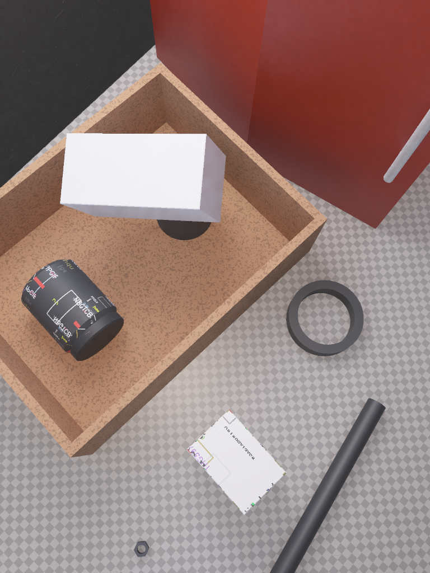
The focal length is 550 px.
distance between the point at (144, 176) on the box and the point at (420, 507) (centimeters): 52.8
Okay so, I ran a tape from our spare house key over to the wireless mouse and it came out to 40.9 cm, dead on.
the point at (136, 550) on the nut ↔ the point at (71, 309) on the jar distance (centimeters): 30.3
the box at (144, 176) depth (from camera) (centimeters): 59.6
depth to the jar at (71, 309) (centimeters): 66.8
